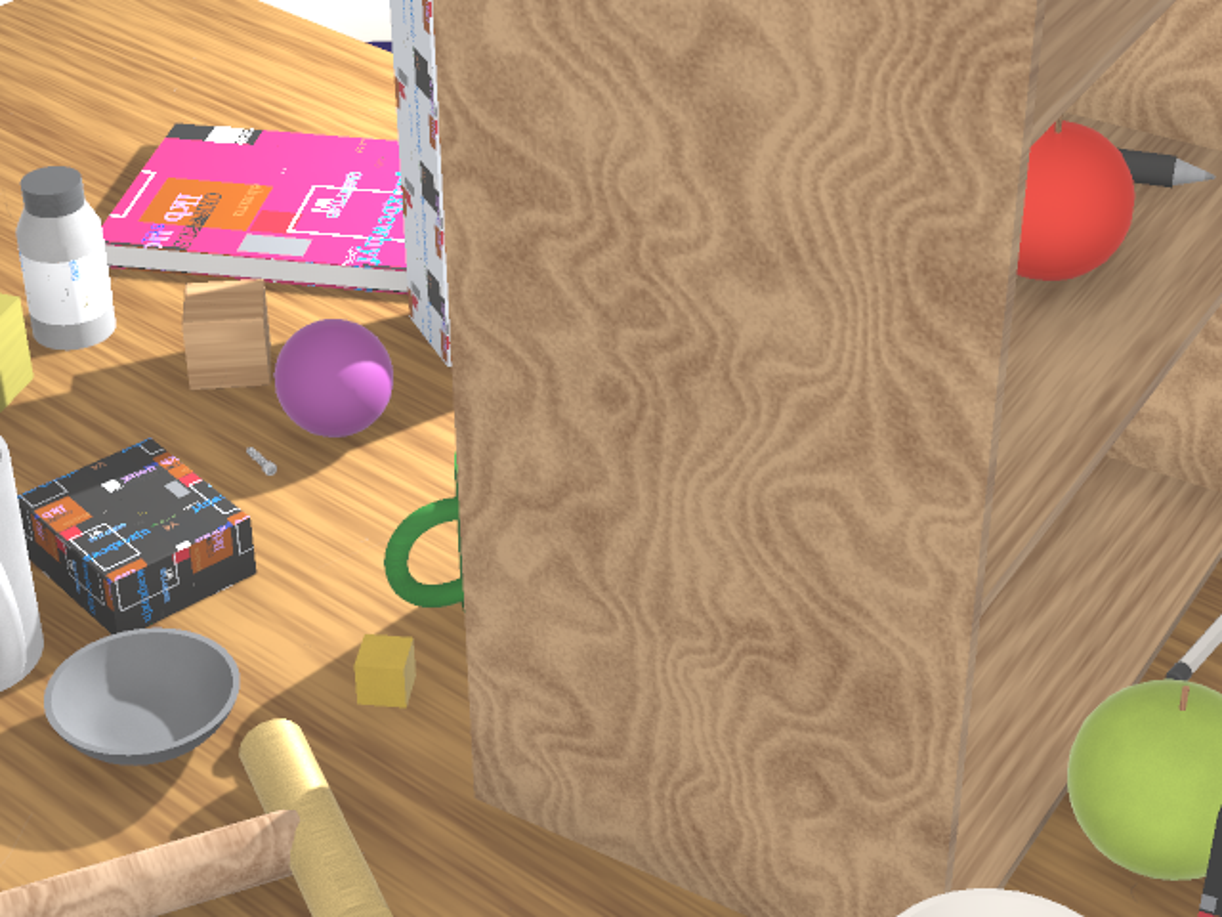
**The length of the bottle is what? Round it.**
9 centimetres.

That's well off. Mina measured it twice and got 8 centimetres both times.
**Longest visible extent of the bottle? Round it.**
8 centimetres.

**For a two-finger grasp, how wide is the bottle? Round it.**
4 centimetres.

